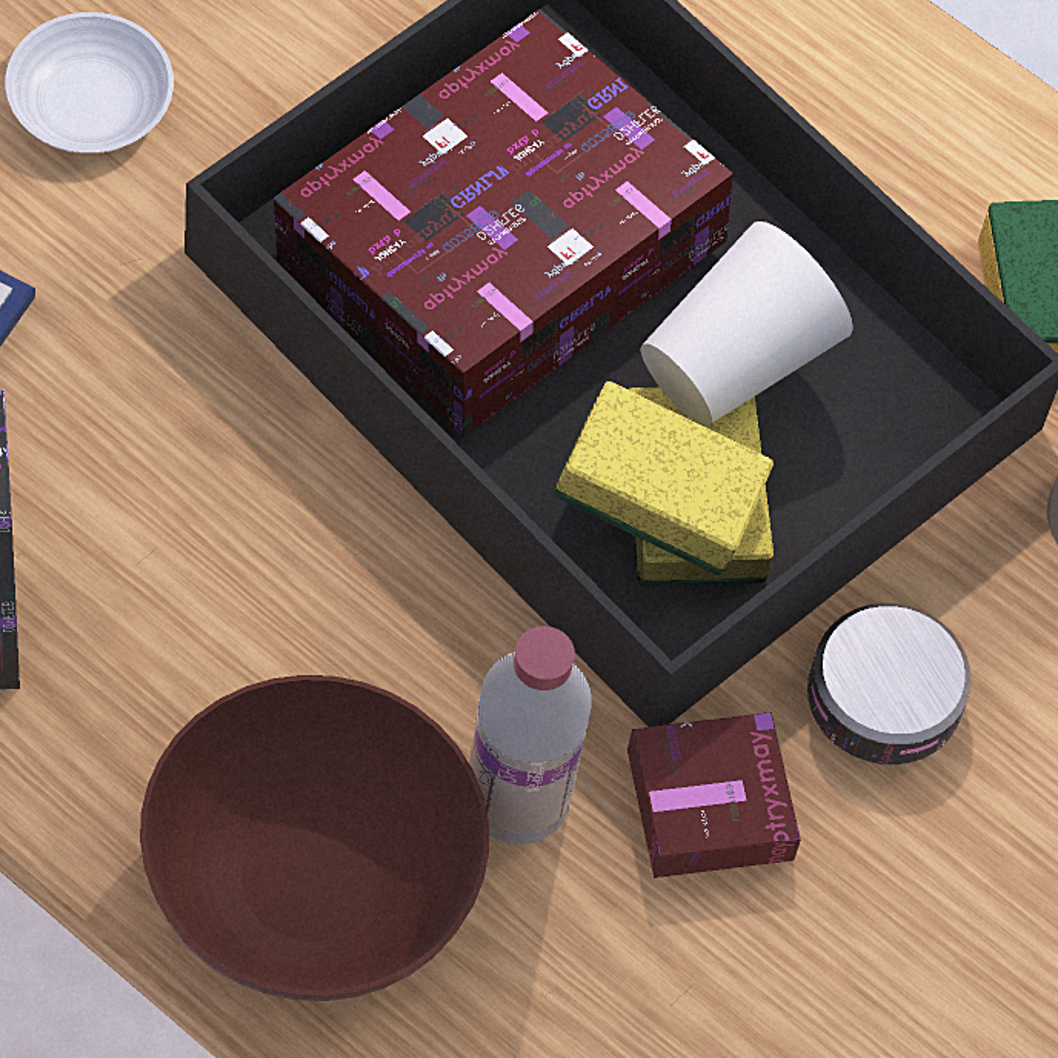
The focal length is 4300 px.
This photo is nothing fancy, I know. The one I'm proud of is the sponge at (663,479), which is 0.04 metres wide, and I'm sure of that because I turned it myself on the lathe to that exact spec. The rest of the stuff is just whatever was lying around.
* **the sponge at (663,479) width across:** 0.04 metres.
